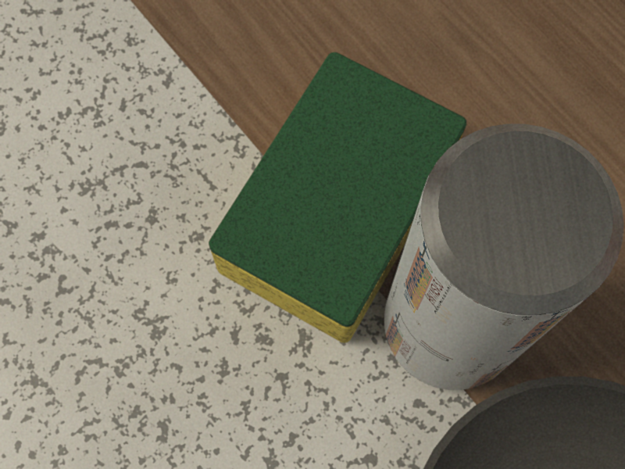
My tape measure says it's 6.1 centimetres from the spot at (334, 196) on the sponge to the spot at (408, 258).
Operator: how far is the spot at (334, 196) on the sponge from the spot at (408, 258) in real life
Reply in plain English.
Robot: Going straight from the spot at (334, 196) on the sponge to the spot at (408, 258) covers 6.1 centimetres.
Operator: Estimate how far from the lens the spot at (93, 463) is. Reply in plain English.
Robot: The distance between the lens and the spot at (93, 463) is 27.5 centimetres.
